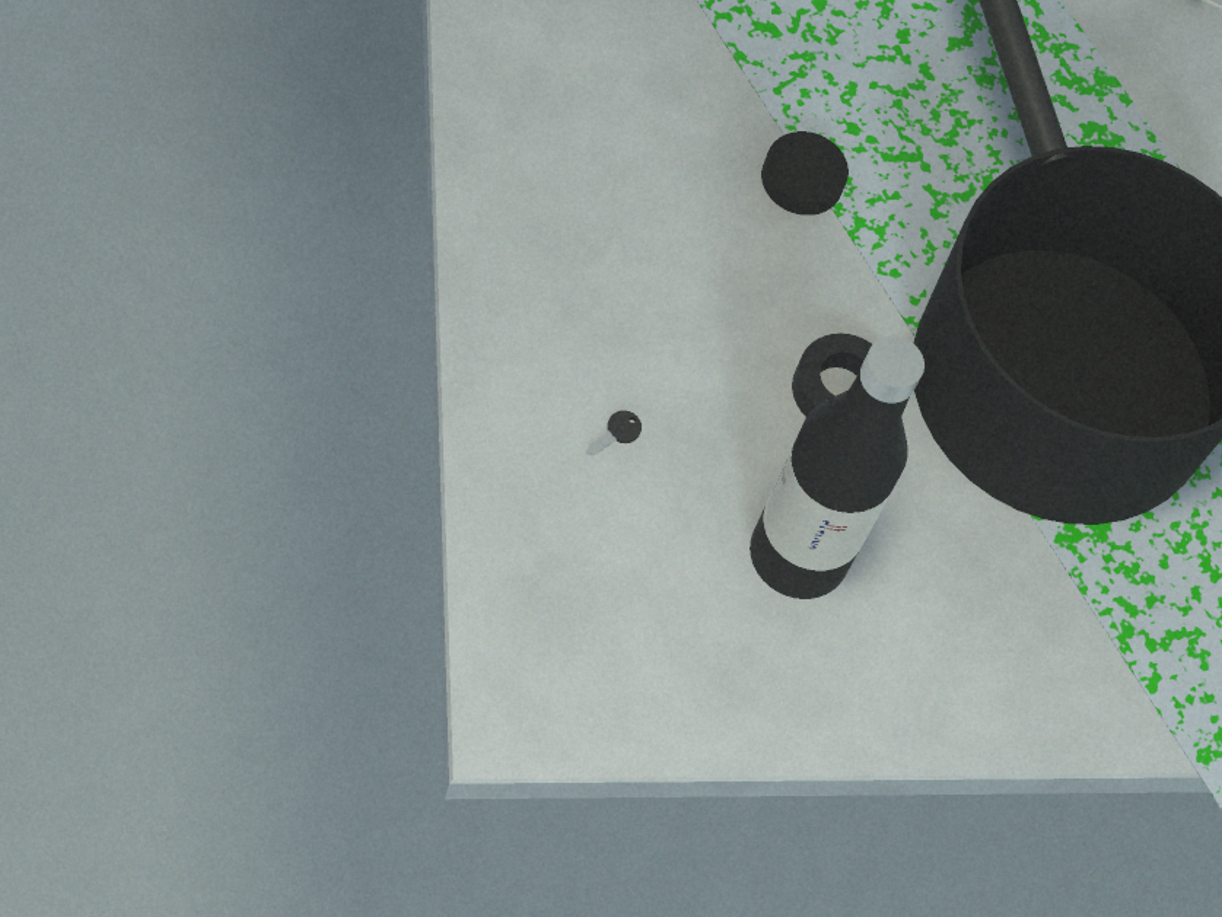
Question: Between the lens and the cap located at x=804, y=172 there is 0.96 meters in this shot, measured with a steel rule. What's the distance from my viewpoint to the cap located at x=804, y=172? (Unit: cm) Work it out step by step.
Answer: Distance from the camera ≈ 96.0 cm (your figure)
There's nothing to calculate: the depth is 96.0 cm.
